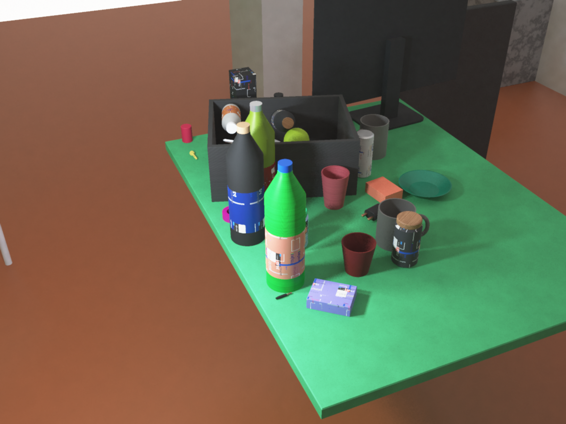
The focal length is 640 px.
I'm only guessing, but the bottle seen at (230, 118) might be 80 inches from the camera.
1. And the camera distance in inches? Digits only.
69.9
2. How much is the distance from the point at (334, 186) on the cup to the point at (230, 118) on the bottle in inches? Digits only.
14.3
